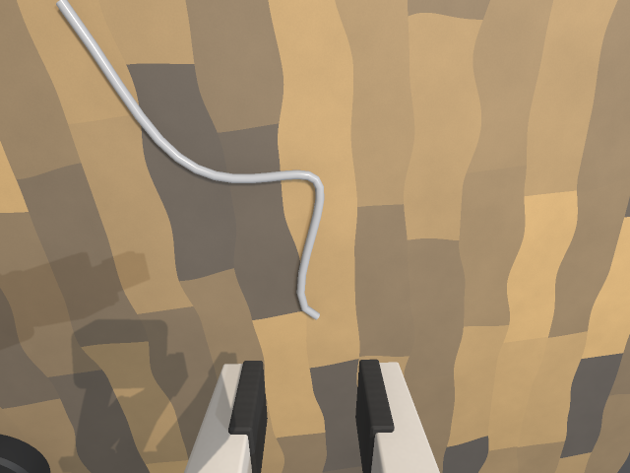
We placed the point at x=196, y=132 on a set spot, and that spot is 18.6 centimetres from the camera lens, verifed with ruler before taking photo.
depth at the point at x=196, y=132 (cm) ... 18.6
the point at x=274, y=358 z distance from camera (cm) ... 25.1
